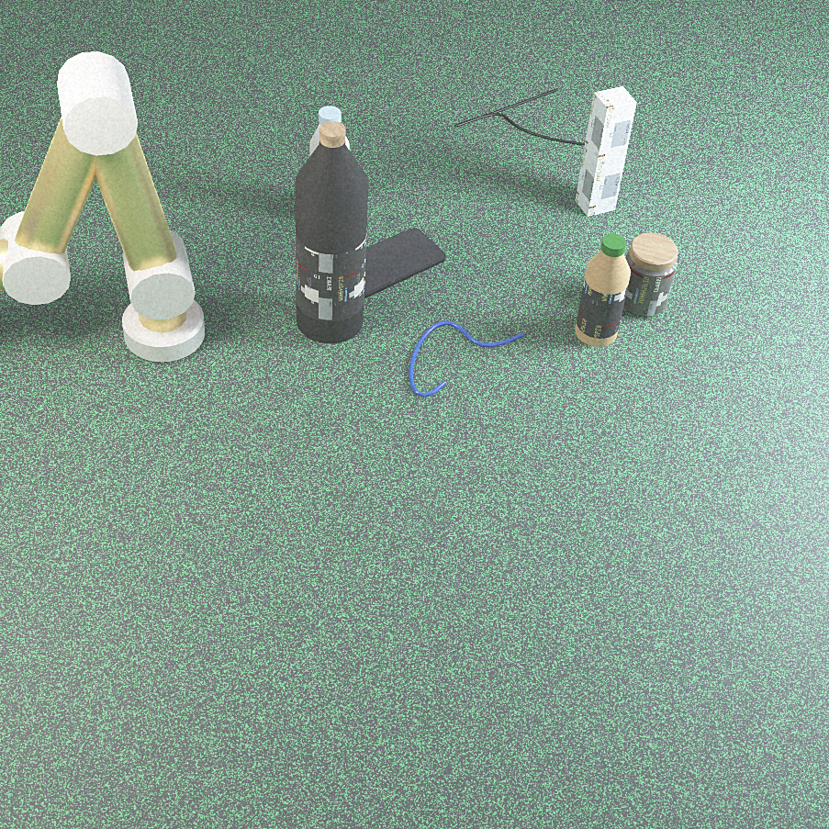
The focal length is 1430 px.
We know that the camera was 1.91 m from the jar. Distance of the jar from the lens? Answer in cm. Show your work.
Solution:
Depth ~ 191.0 cm (as stated)
So the depth is 191.0 cm.
